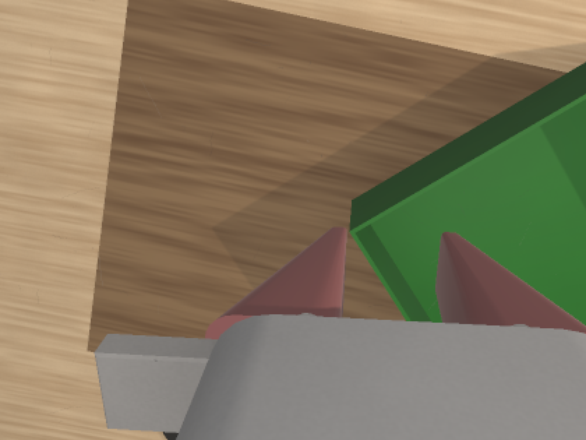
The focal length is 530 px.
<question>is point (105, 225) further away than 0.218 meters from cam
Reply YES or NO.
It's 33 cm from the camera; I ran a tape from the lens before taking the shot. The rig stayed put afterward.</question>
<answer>YES</answer>
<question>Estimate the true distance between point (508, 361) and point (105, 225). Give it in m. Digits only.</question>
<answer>0.297</answer>
